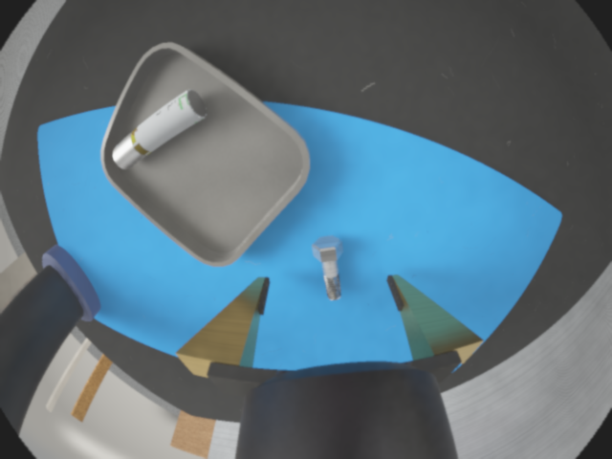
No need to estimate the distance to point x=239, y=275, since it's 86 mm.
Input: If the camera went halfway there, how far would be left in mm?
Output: 43 mm.
